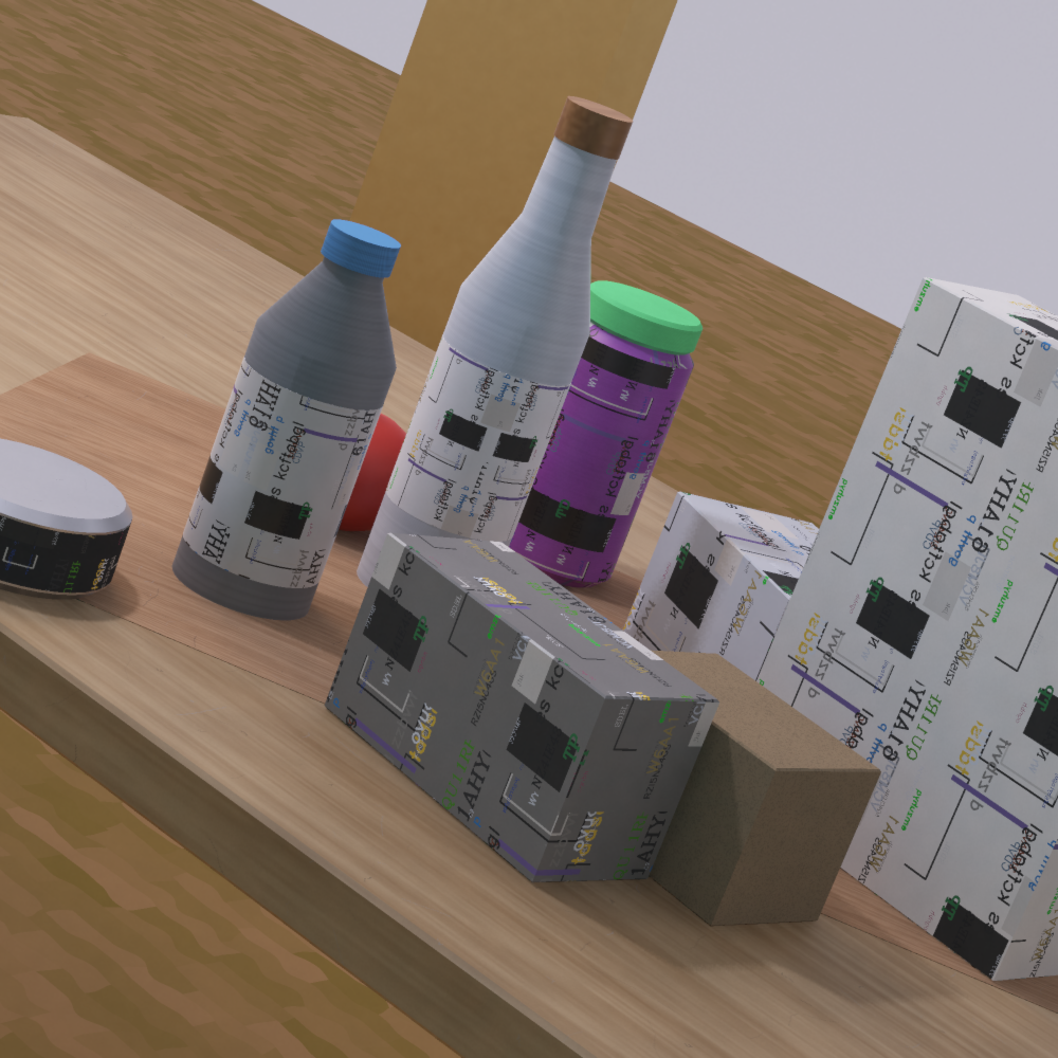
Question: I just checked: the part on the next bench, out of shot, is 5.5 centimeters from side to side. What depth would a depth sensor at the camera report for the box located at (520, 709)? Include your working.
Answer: Actual span ≈ 9.6 cm
Opposite edges: (443, 807), (589, 606)
Span in pixels = √((589 − 443)² + (807 − 606)²) = 248 px
Focal length ≈ 2870 px
Depth = focal length × actual span ÷ span in pixels = 2870 × 9.6 ÷ 248 = 111.1 cm
